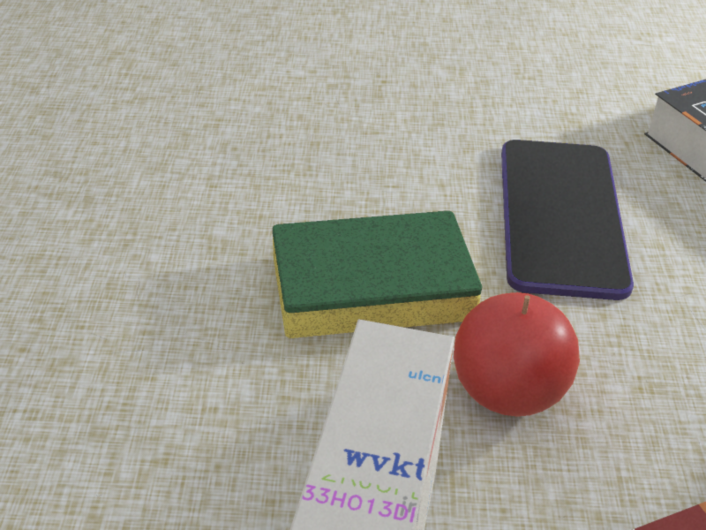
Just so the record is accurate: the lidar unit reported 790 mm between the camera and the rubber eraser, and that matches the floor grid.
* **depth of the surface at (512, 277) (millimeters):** 549
